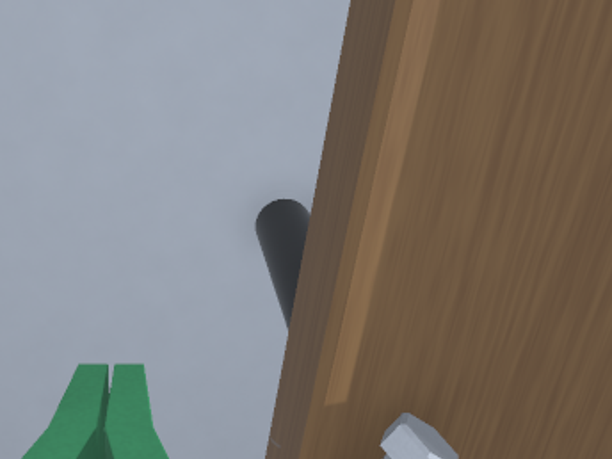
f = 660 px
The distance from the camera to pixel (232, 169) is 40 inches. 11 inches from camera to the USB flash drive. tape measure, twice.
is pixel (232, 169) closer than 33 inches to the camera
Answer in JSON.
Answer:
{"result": false}
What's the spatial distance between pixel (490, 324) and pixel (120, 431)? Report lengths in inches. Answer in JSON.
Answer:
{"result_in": 3}
